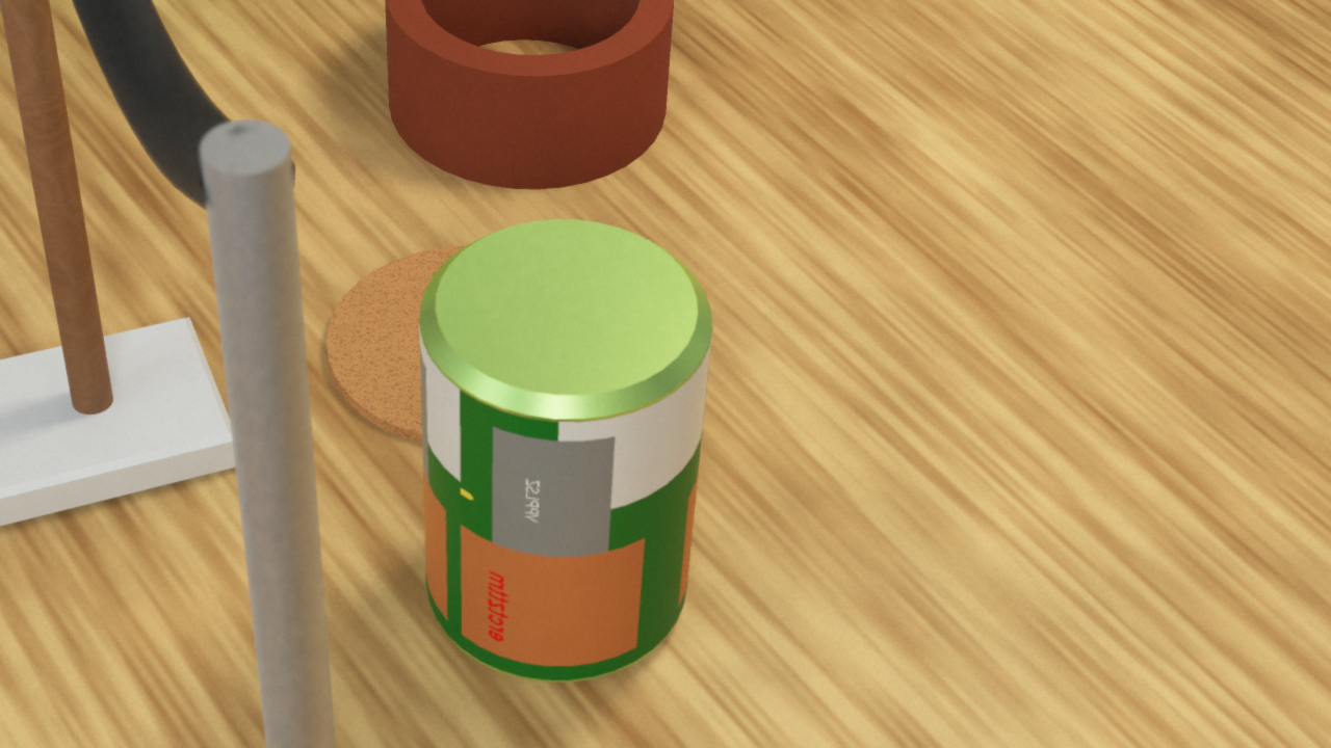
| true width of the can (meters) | 0.072 |
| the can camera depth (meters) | 0.54 |
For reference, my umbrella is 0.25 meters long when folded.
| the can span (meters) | 0.126 |
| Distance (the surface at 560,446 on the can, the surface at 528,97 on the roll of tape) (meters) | 0.224 |
